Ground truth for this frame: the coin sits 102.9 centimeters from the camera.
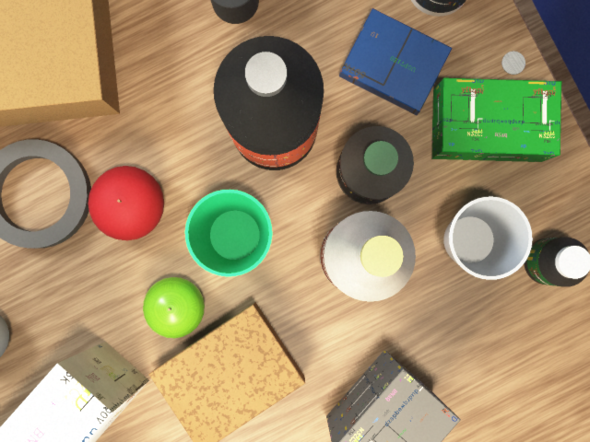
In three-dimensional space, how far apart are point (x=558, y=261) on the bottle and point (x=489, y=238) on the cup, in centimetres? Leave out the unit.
10.9

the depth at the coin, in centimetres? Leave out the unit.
102.9

